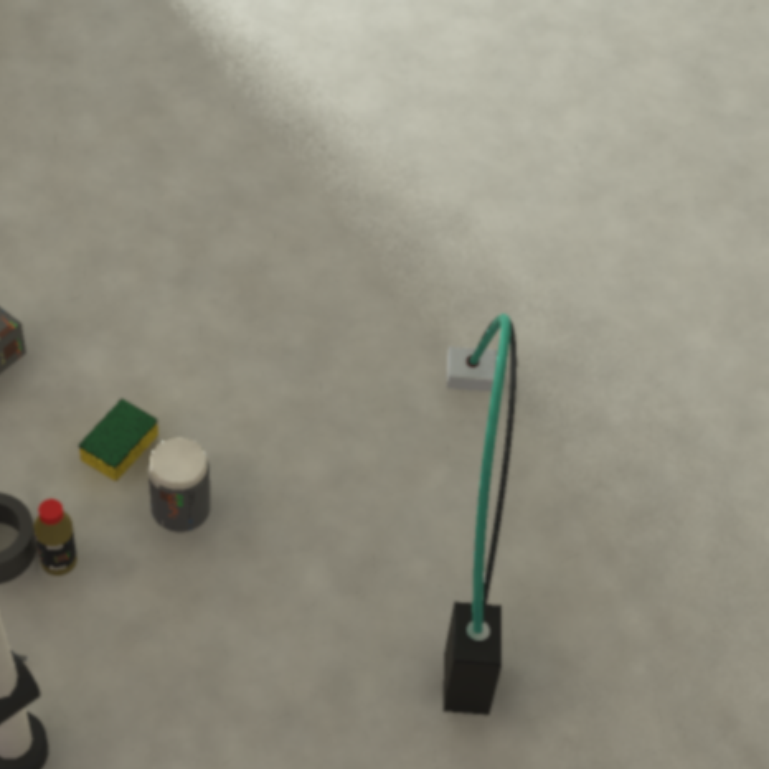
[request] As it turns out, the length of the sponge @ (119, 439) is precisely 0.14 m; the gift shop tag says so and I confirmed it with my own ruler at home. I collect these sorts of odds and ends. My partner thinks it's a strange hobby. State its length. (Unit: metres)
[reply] 0.14
